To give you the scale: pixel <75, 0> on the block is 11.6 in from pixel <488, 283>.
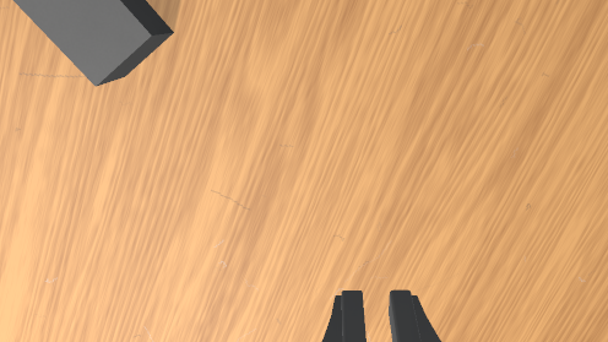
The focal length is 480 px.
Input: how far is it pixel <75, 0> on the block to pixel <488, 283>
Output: 11.6 in.
